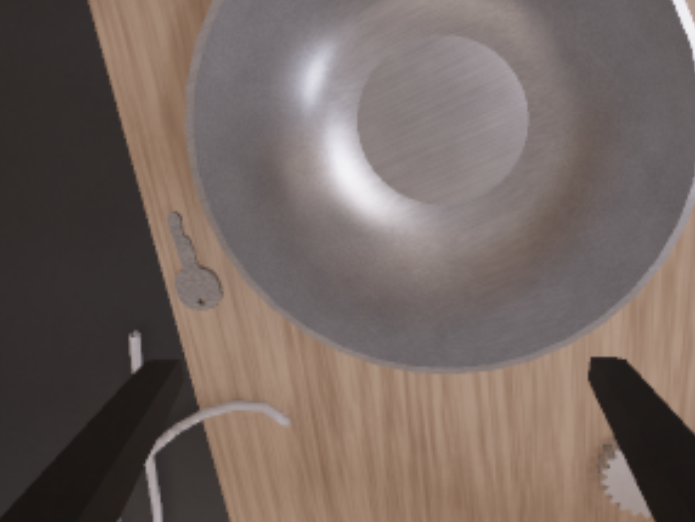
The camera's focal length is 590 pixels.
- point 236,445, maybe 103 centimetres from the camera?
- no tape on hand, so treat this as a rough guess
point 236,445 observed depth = 36 centimetres
